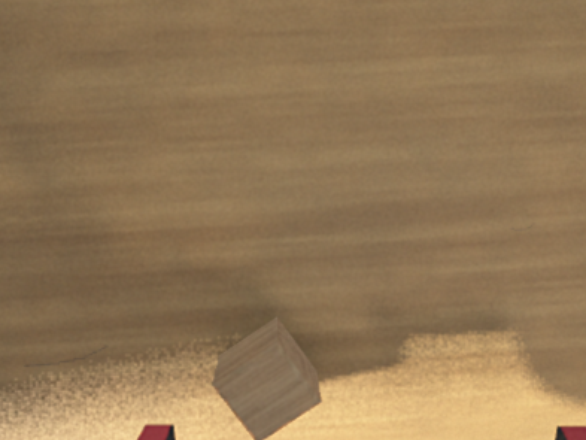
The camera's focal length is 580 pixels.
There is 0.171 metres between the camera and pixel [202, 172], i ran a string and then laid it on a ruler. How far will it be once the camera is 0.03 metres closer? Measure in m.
0.141

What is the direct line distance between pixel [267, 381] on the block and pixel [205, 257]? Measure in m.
0.041

